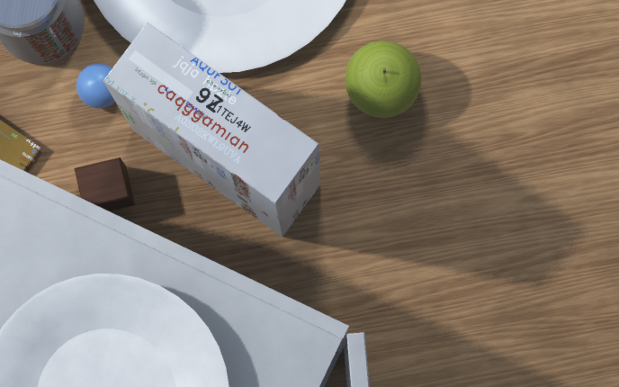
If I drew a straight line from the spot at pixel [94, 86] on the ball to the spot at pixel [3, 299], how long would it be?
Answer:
roughly 27 cm
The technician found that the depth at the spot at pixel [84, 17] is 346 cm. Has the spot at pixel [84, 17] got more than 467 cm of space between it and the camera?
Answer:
no
